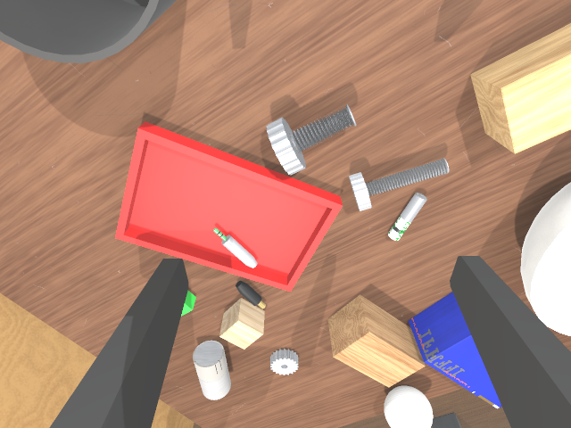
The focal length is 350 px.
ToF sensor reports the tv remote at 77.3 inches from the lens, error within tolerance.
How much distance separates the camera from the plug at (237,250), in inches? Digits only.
11.9

